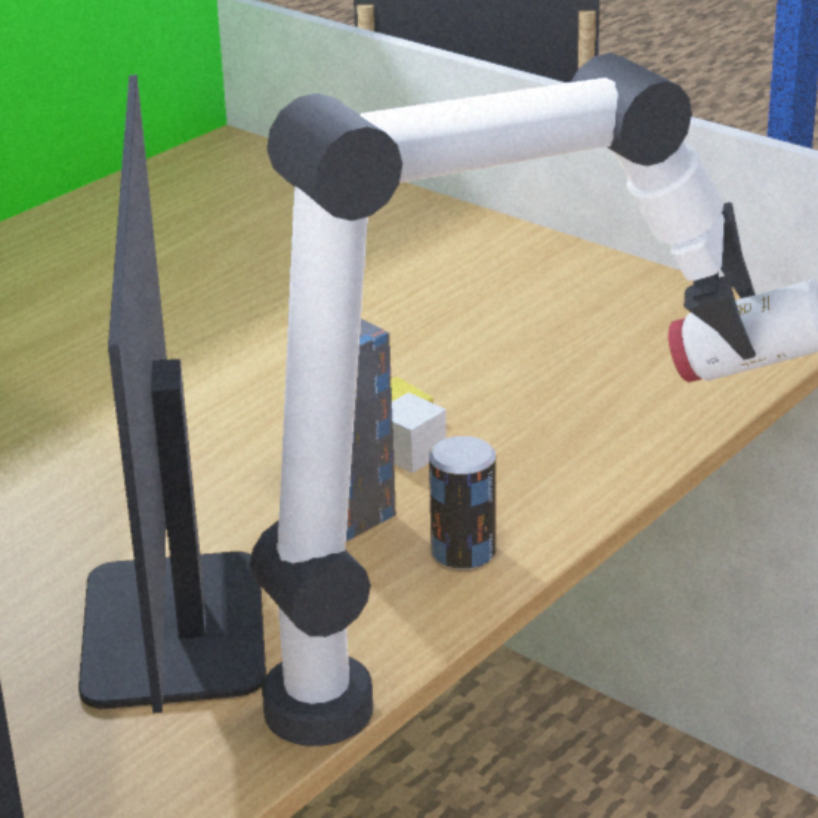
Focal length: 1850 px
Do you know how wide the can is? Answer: The width of the can is 6 centimeters.
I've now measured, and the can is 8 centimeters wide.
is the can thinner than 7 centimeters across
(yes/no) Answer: No.
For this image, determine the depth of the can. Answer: Seen from the camera, the can lies at a depth of 231 centimeters.
